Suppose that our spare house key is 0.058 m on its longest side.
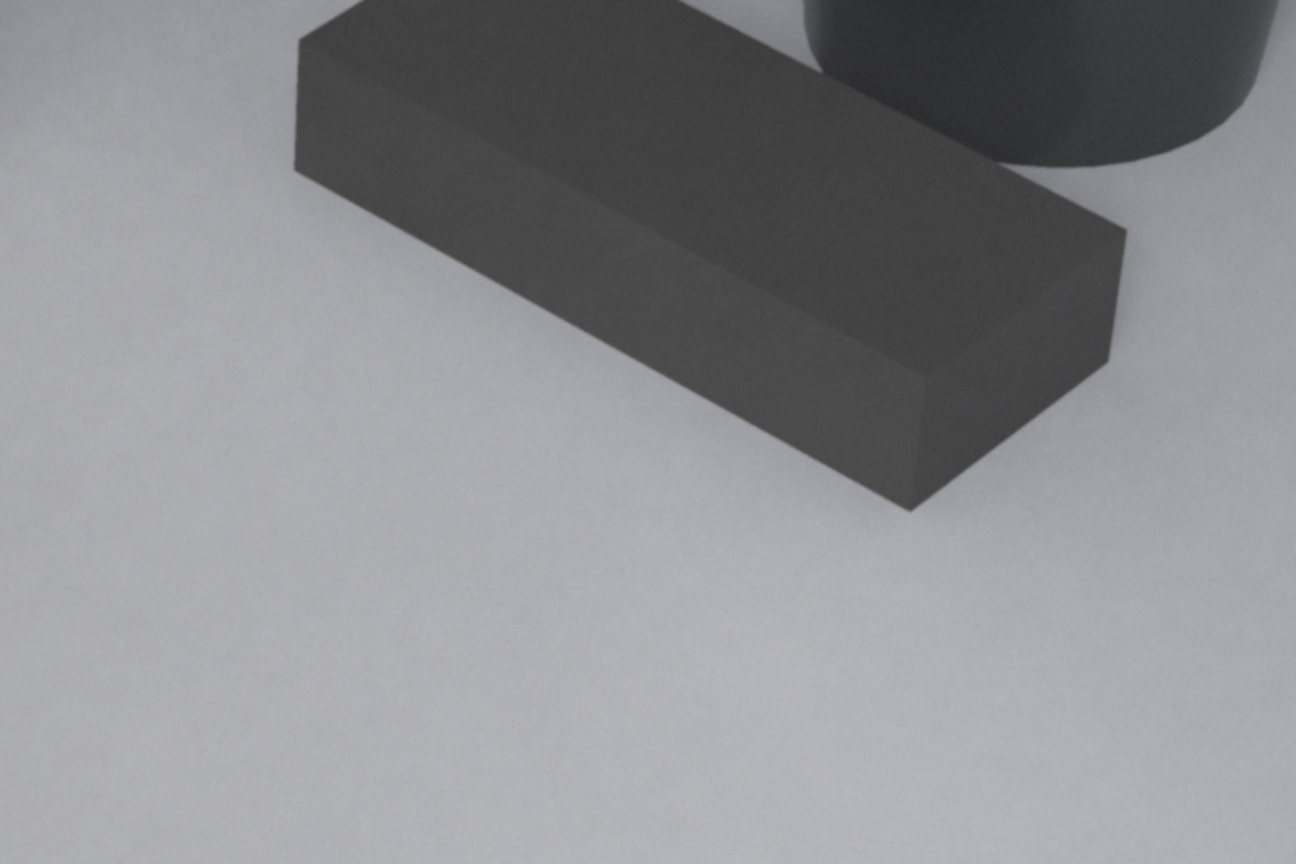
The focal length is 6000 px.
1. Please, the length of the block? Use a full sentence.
The overall length of the block works out to 0.098 m.
